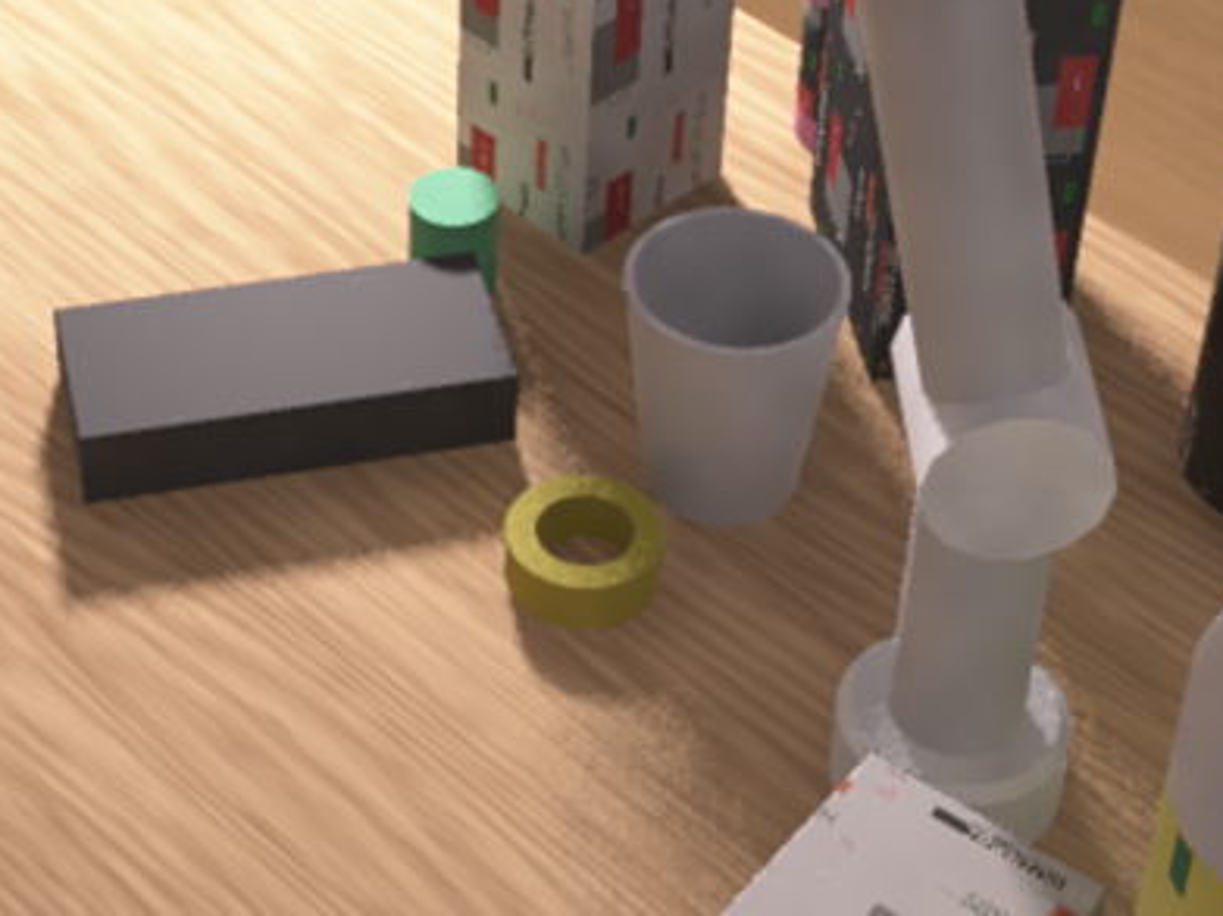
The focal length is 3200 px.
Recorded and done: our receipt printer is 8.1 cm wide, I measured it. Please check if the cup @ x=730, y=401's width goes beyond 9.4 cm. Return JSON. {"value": false}
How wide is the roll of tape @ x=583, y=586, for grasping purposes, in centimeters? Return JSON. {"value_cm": 4.9}
